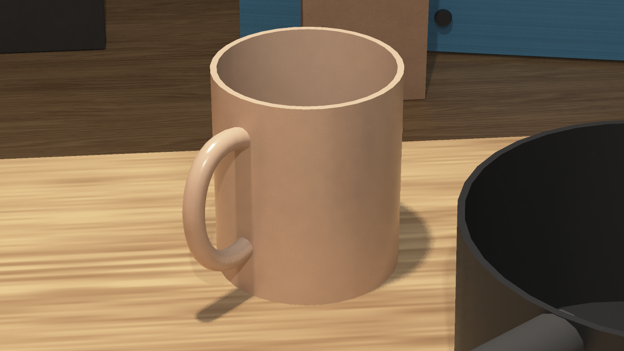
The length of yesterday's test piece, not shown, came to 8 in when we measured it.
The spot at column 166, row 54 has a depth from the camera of 96 in.
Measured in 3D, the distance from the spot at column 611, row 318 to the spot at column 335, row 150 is 6 in.
